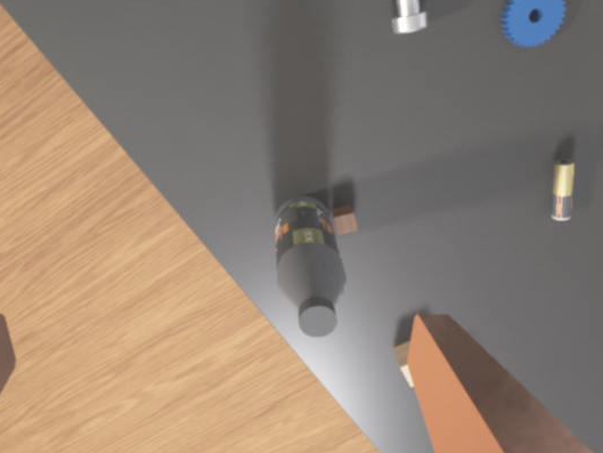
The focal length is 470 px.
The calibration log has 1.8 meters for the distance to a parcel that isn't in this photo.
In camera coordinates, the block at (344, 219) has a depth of 0.513 meters.
